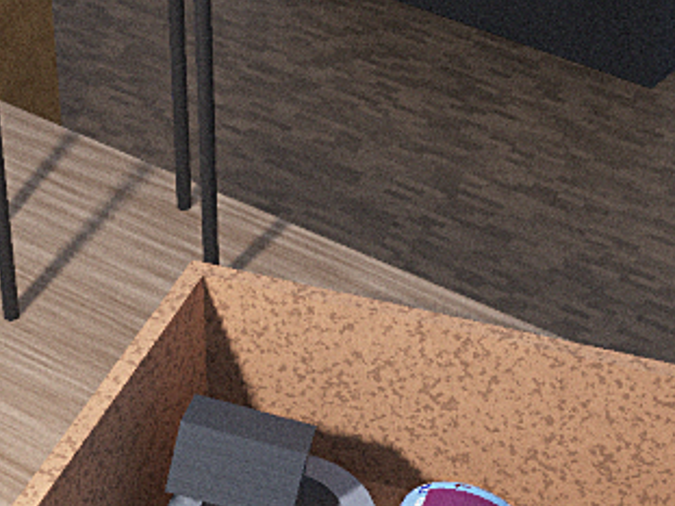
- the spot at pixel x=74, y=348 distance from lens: 49.5 inches
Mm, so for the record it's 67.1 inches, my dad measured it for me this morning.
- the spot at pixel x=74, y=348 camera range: 67.1 inches
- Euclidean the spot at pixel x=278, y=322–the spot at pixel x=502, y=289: 72.2 inches
